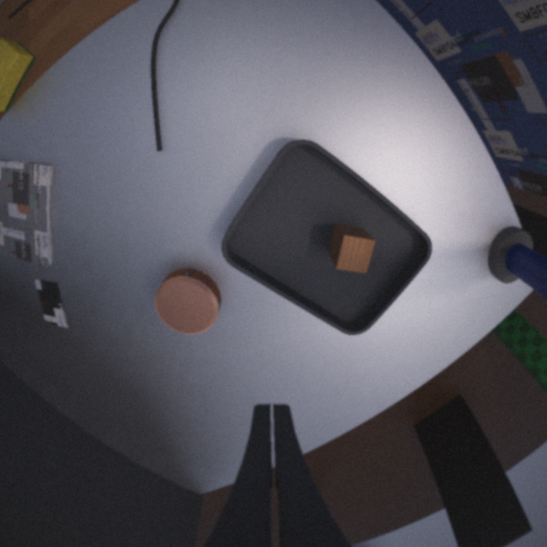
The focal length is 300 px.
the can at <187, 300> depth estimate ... 363 mm
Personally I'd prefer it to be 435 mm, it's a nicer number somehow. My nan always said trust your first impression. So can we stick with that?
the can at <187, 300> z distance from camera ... 363 mm
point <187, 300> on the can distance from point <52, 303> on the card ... 263 mm
